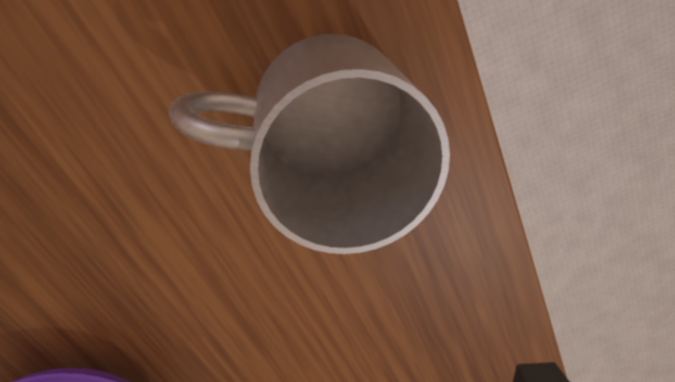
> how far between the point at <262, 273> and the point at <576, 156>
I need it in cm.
Approx. 112.7 centimetres.
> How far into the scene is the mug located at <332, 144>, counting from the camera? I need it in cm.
Approx. 27.3 centimetres.
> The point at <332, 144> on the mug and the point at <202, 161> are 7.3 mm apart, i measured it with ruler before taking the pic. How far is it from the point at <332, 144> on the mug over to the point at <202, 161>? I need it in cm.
It looks closer to 7.3 centimetres, so I'd double-check that 7.3 mm.
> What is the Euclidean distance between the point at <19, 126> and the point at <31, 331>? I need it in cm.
Approx. 13.9 centimetres.
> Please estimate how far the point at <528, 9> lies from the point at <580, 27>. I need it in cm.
Approx. 13.5 centimetres.
